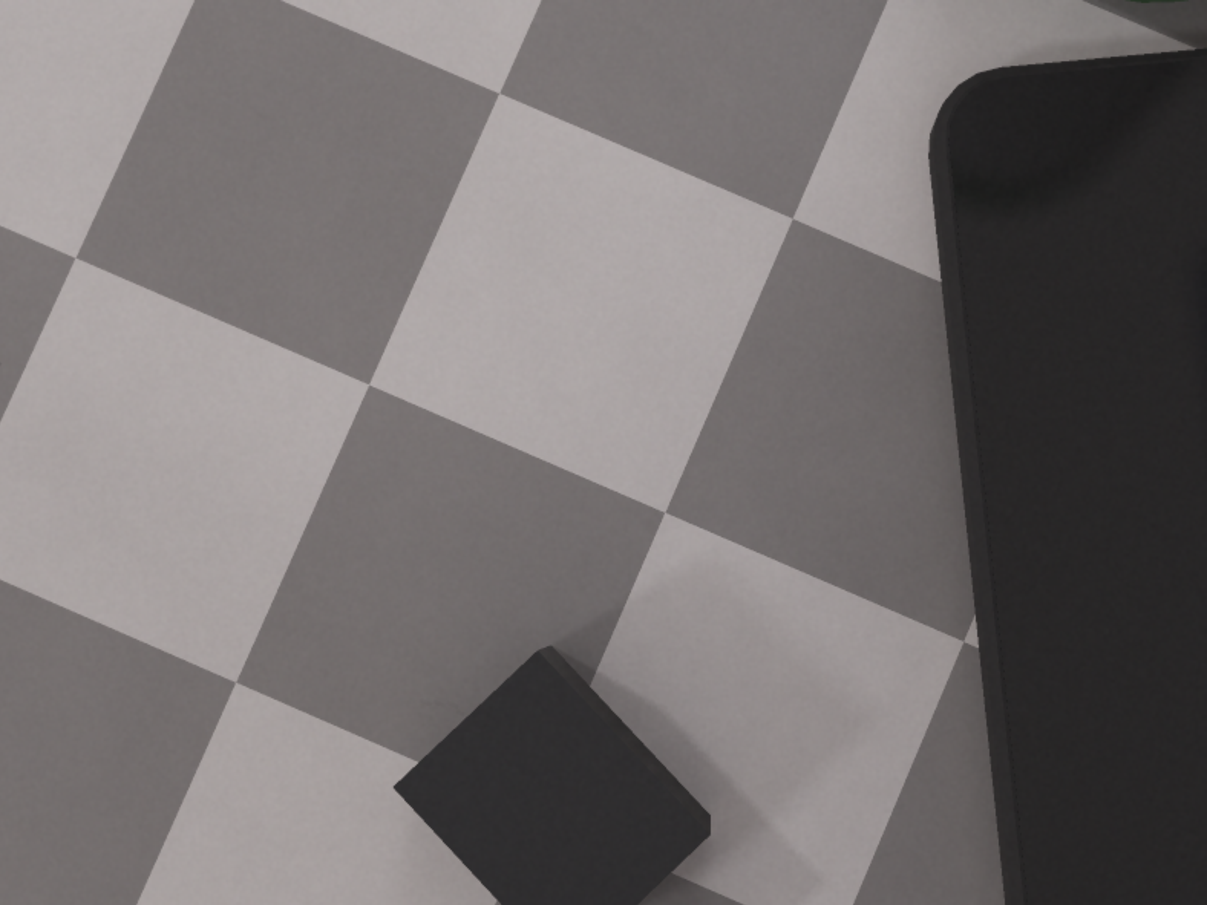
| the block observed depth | 21 cm. |
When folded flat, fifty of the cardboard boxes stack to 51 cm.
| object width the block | 3 cm. |
